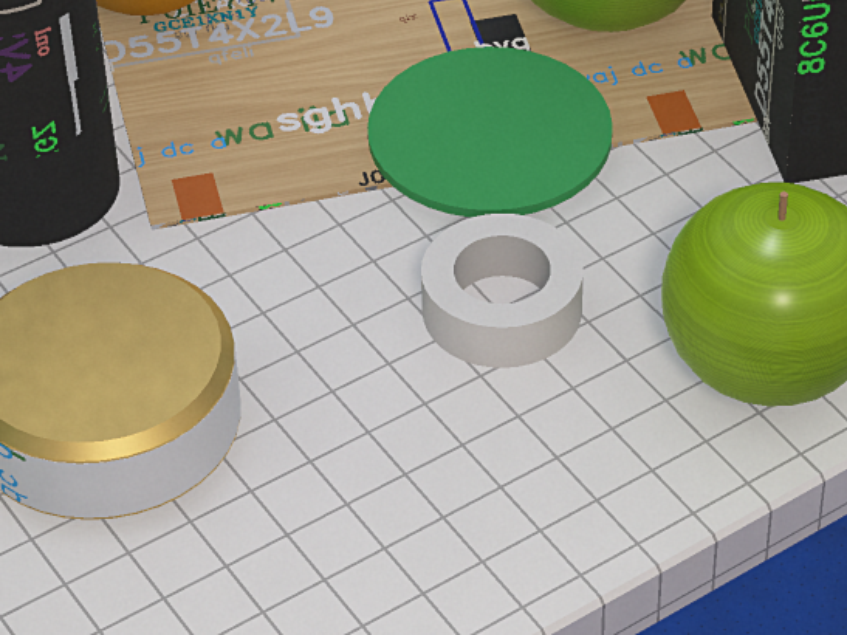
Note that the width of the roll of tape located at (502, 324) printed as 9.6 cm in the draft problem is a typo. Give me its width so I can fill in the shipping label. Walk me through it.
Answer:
Distance ≈ 91.1 cm
Opposite edges: (421, 291), (581, 291)
Size in the image = 581 − 421 = 160 px
Focal length ≈ 2790 px
True size = distance × size in the image / focal length = 91.1 × 160 / 2790 = 5.2 cm
